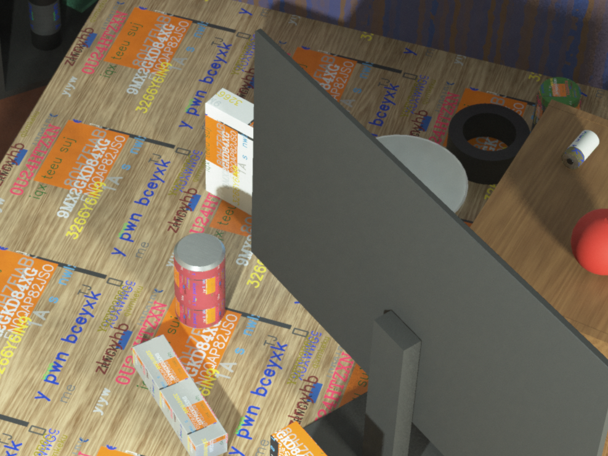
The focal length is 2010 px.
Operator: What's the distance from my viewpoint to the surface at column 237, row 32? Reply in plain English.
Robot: The depth of the surface at column 237, row 32 is 3.02 m.
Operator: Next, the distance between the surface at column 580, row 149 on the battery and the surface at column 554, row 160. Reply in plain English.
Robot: Going straight from the surface at column 580, row 149 on the battery to the surface at column 554, row 160 covers 0.04 m.
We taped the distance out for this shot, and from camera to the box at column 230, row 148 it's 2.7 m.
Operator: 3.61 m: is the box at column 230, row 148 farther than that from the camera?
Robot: No
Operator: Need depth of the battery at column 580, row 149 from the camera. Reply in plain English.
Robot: The distance between the lens and the battery at column 580, row 149 is 2.48 m.
